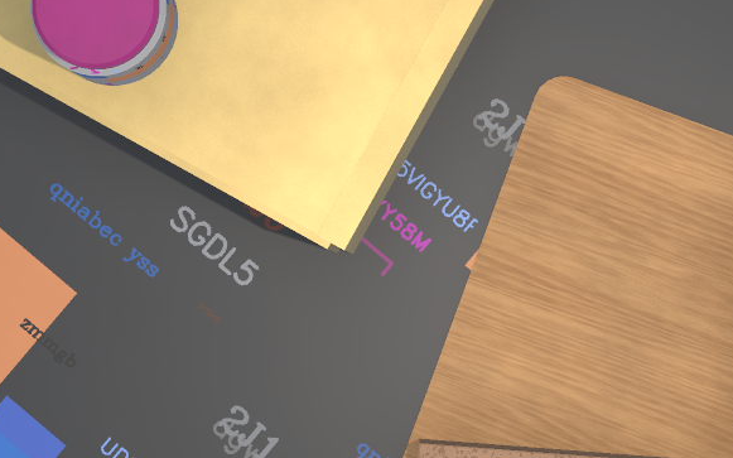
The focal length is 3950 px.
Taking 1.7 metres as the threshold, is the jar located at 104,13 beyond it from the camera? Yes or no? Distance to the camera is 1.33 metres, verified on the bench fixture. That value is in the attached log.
no
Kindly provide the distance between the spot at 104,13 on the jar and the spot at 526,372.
~0.31 metres
